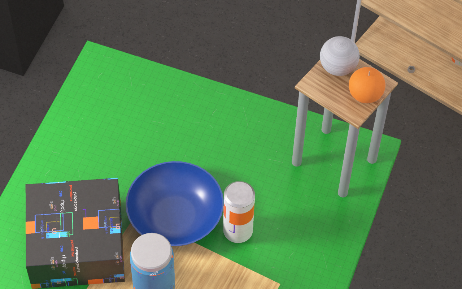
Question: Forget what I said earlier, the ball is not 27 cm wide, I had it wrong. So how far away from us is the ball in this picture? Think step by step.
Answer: Actual size ≈ 6.5 cm
Edge pixels: (325, 70), (353, 42)
Size in pixels = √((353 - 325)² + (70 - 42)²) = 40 px
Focal length ≈ 1240 px
Depth = focal length × actual size / size in pixels = 1240 × 6.5 / 40 = 201.5 cm
